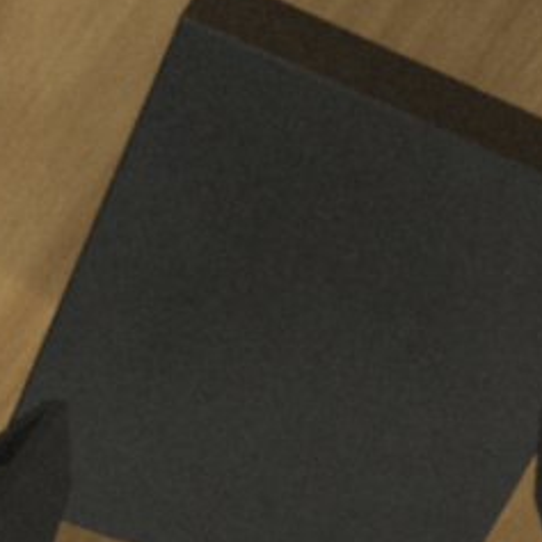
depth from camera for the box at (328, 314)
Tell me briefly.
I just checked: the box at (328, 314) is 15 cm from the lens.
15 cm from the camera.
